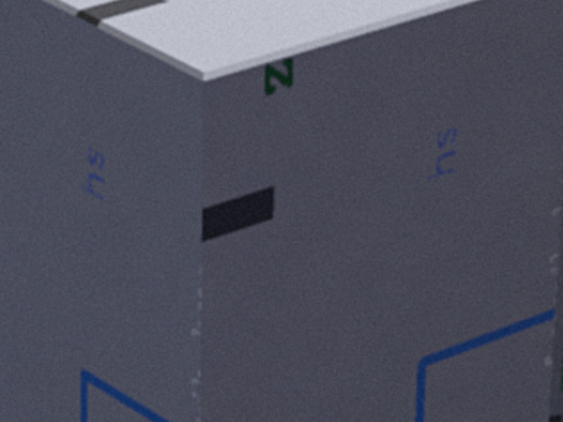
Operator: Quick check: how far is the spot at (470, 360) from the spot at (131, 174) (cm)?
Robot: 6.7 centimetres.
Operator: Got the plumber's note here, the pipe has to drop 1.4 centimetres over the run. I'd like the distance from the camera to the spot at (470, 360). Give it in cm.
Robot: 54.3 centimetres.
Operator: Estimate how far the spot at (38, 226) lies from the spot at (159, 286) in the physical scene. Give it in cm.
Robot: 2.9 centimetres.
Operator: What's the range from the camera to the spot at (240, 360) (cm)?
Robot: 51.1 centimetres.
